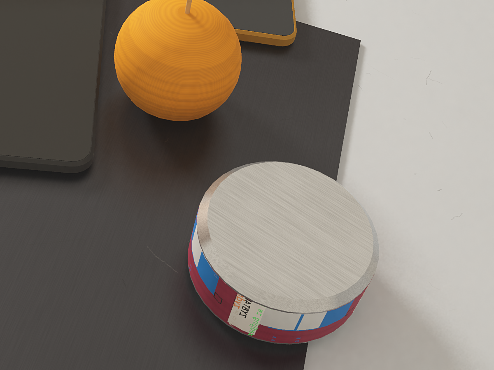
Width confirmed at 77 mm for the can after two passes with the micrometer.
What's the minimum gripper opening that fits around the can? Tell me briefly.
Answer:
That's given as 77 mm.
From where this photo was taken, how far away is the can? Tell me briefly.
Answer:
345 mm.
